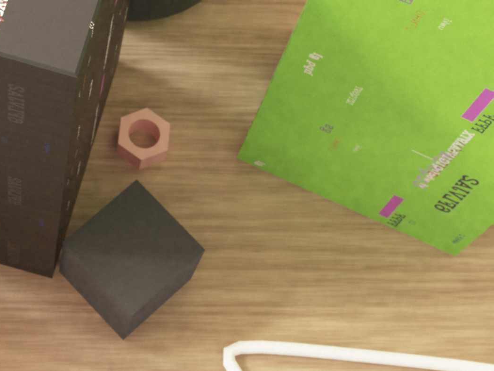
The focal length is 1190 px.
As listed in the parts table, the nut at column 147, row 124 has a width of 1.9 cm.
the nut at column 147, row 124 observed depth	45.4 cm
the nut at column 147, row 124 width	1.9 cm
